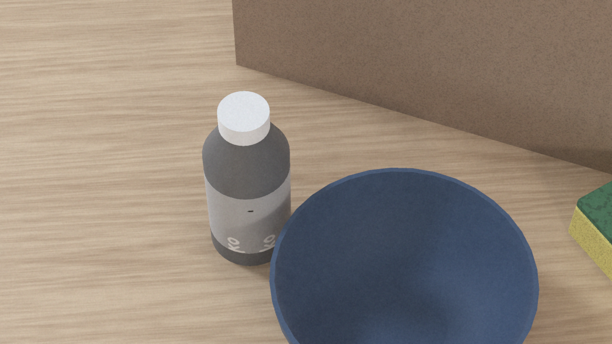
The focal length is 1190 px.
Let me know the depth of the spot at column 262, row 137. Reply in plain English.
The camera is 682 millimeters from the spot at column 262, row 137.

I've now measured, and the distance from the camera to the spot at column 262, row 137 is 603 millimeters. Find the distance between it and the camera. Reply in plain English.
603 millimeters, as you mentioned.

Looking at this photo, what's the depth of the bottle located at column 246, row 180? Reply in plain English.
The camera is 612 millimeters from the bottle located at column 246, row 180.

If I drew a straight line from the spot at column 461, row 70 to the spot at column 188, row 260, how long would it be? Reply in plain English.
192 millimeters

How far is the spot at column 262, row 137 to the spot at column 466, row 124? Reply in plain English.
I get 173 millimeters.

